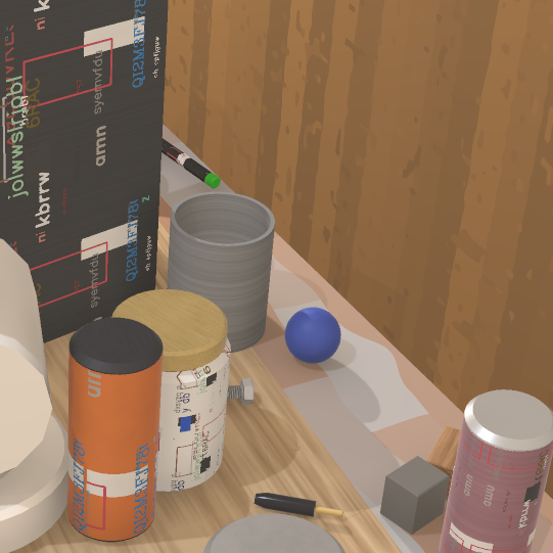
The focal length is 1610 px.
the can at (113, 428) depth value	91.8 cm.
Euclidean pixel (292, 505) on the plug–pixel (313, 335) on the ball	15.6 cm.
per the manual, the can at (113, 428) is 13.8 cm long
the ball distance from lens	111.5 cm.
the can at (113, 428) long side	13.8 cm.
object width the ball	3.9 cm.
